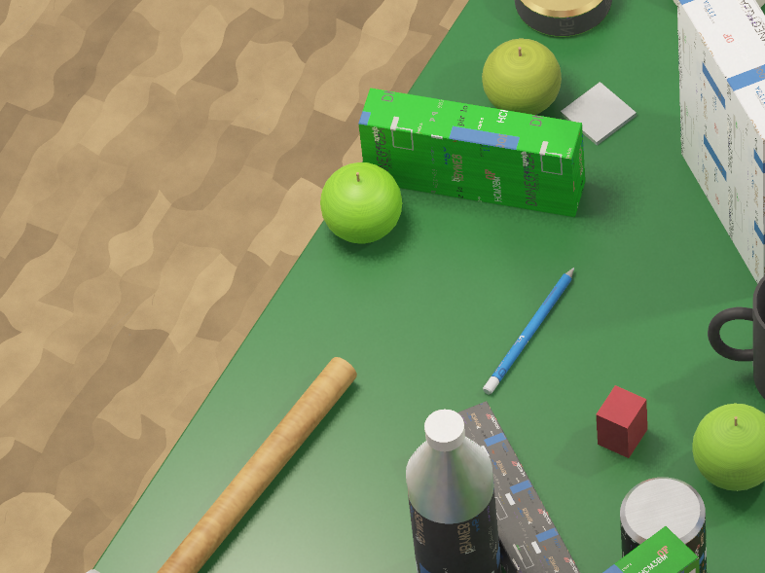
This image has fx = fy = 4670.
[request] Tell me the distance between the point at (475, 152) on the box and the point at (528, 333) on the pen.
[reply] 0.16 m.
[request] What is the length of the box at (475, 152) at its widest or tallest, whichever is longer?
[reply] 0.19 m.
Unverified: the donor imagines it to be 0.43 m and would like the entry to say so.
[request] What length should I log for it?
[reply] 0.19 m.
